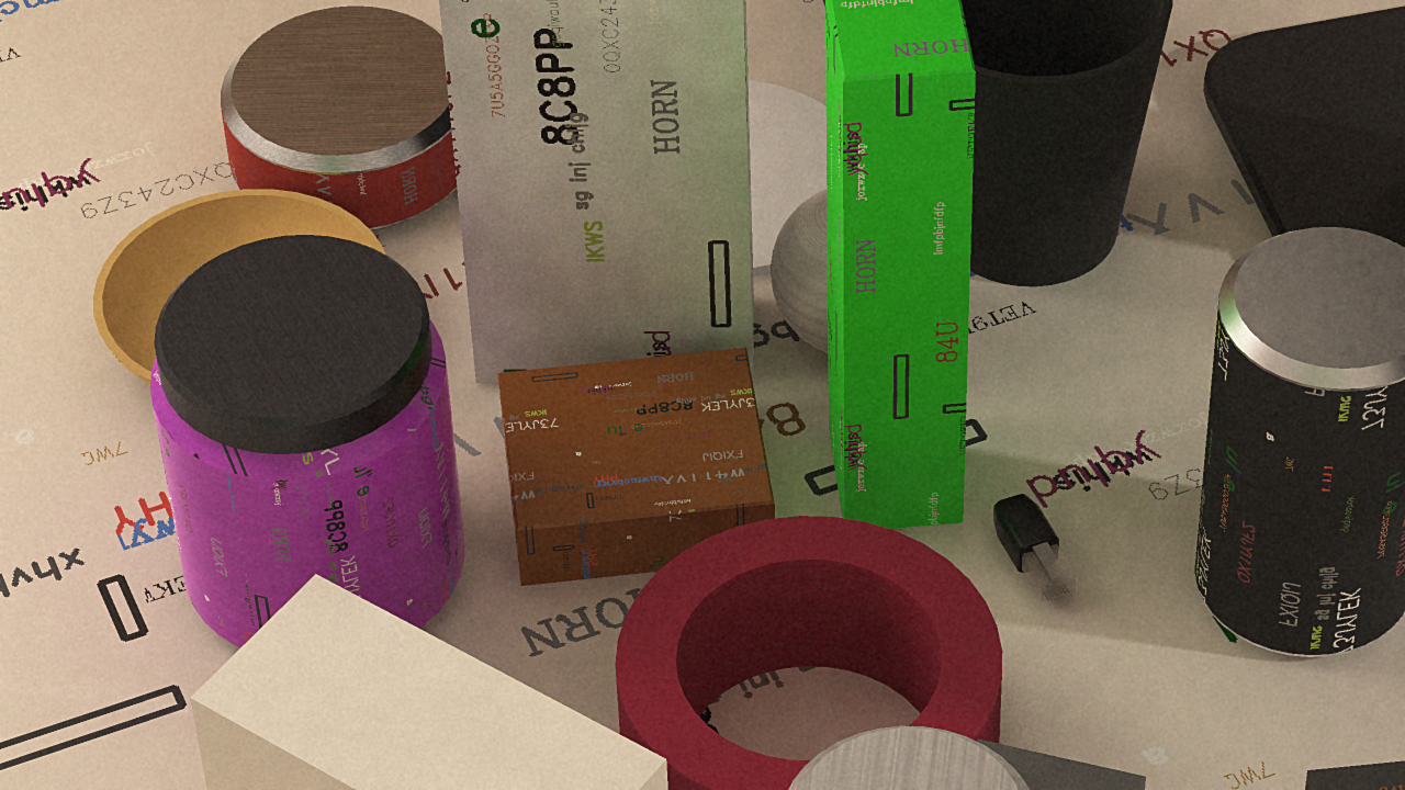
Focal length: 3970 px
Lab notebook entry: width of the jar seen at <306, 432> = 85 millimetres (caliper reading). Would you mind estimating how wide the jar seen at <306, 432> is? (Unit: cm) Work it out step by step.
Real span ≈ 8.5 cm (given)
So the width is 8.5 cm.
